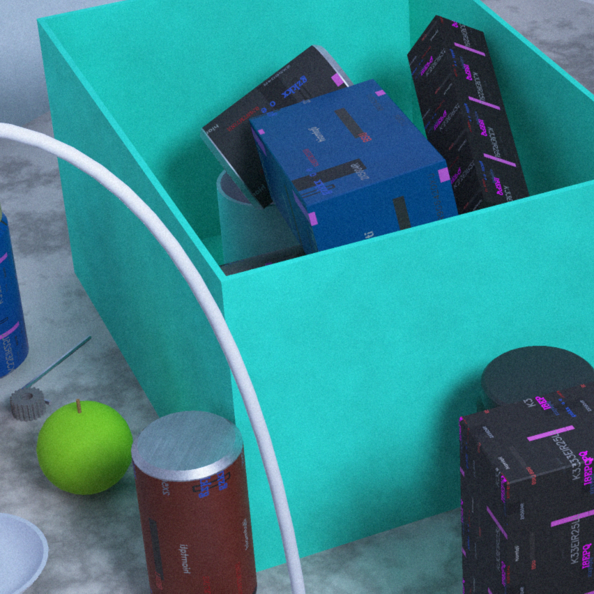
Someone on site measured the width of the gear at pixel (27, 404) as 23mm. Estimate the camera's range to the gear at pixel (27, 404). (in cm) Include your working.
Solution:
True size = 2.3 cm (your figure)
Endpoints: (11, 407), (44, 401)
Size in the image = √((44 − 11)² + (407 − 401)²) = 34 px
Focal length ≈ 1920 px
Depth = focal length × true size / size in the image = 1920 × 2.3 / 34 = 129.9 cm
